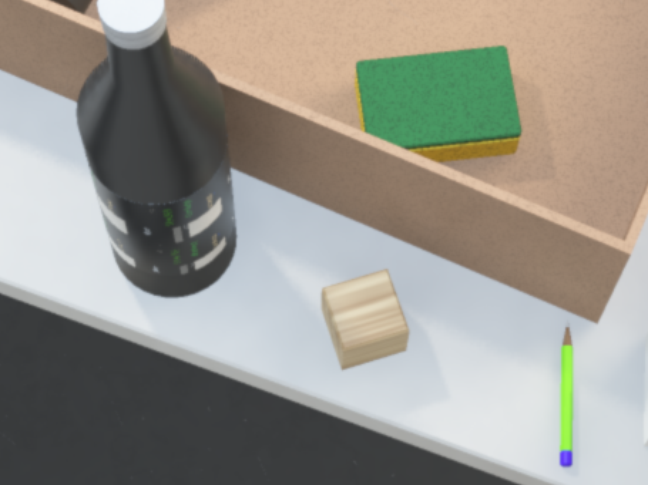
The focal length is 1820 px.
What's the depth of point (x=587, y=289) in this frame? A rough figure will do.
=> 41 inches.
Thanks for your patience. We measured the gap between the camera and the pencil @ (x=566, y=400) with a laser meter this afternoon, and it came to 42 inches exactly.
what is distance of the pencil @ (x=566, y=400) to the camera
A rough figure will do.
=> 42 inches.
